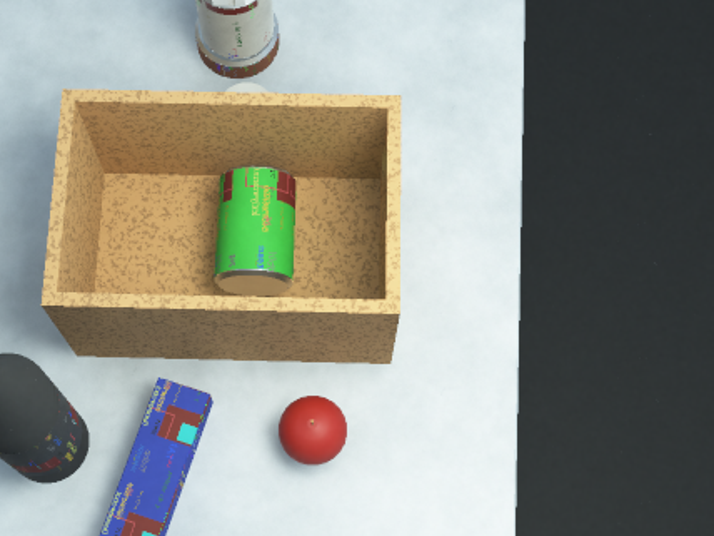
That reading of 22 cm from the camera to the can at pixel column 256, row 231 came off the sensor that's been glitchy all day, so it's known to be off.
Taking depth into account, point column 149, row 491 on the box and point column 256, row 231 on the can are 25.5 cm apart.
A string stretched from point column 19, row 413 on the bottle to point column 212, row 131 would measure 33.2 cm.
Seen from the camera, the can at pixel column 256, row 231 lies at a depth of 123.4 cm.
